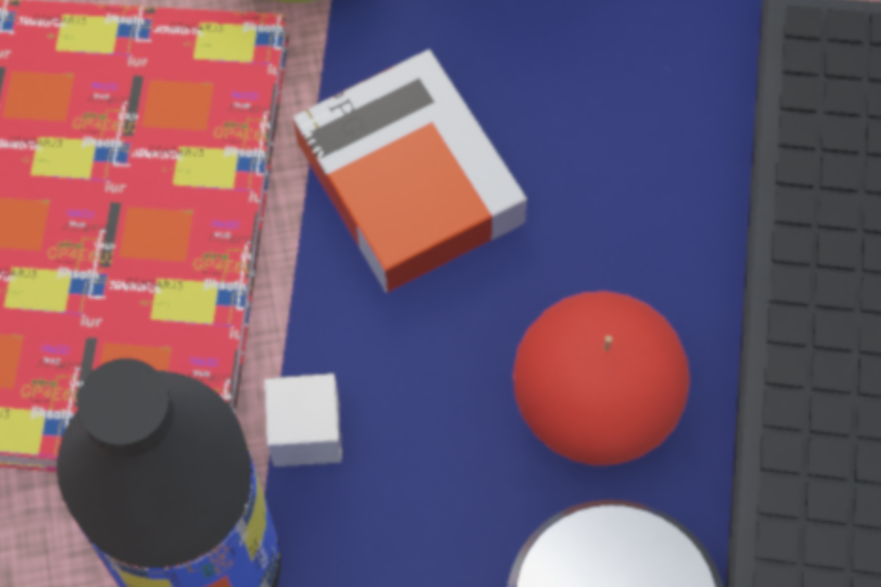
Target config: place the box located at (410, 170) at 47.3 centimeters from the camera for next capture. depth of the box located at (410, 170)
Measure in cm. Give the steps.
Physical span ≈ 7.3 cm
Endpoints: (338, 212), (477, 129)
Span in pixels = sqrt((477 - 338)^2 + (212 - 129)^2) = 162 px
Focal length ≈ 1810 px
Distance from the camera = focal length * physical span / span in pixels = 1810 * 7.3 / 162 = 81.6 cm
